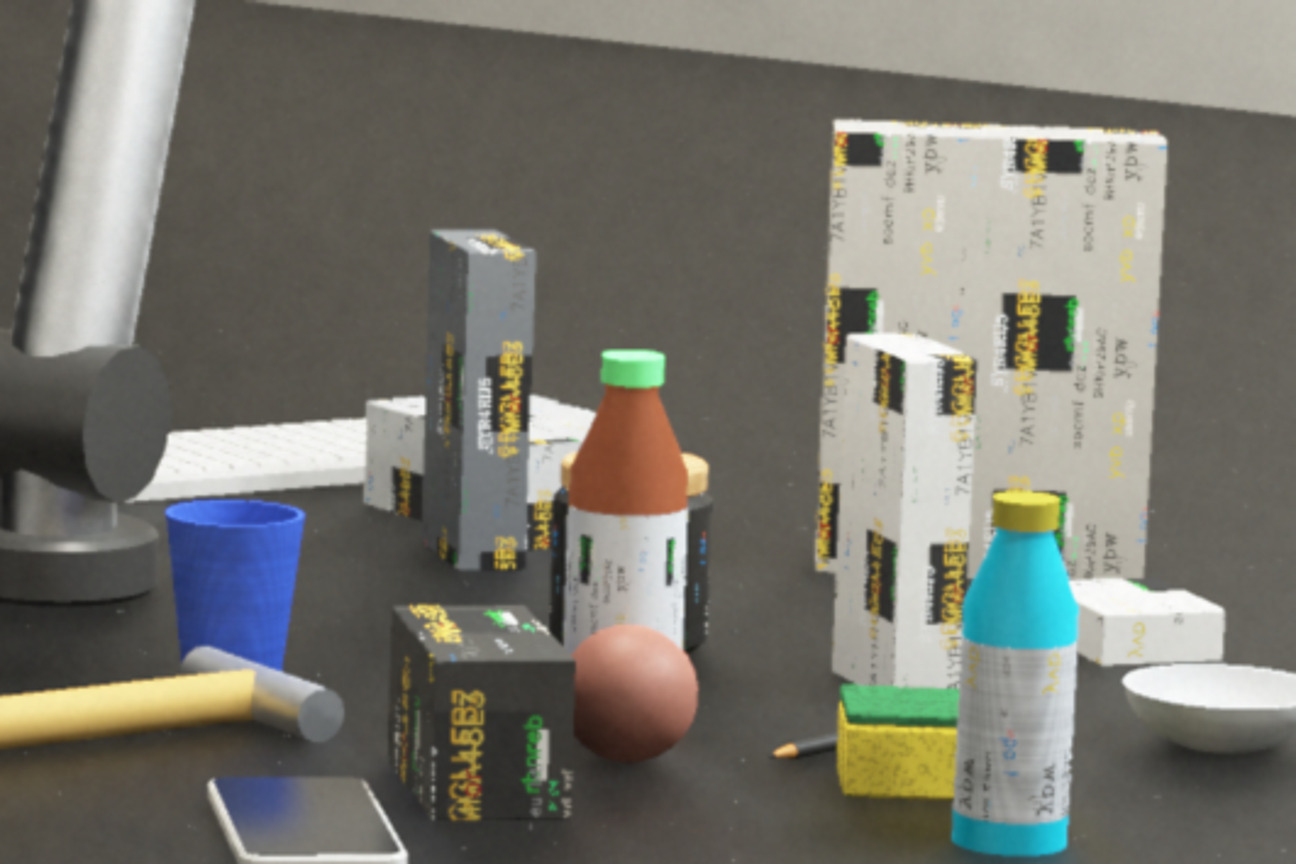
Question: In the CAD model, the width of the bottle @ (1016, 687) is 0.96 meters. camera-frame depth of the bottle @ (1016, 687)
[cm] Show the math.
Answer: 0.96 meters can't be right, so I'll go by the picture.
Physical size ≈ 5.1 cm
Edge pixels: (959, 671), (1072, 677)
Size in the image = √((1072 - 959)² + (677 - 671)²) = 113 px
Focal length ≈ 5680 px
Depth = focal length · physical size / size in the image = 5680 · 5.1 / 113 = 256.4 cm
